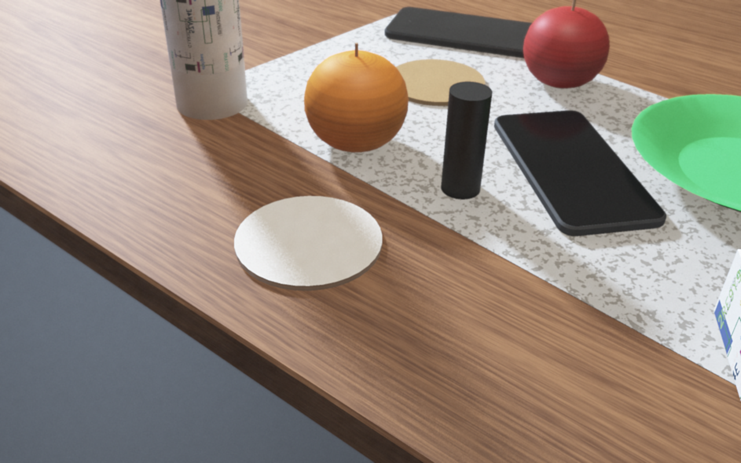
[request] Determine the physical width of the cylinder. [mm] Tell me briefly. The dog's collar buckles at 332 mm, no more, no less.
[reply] Around 27 mm across.
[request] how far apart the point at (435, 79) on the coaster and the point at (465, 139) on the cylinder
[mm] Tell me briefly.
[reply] Just about 189 mm.
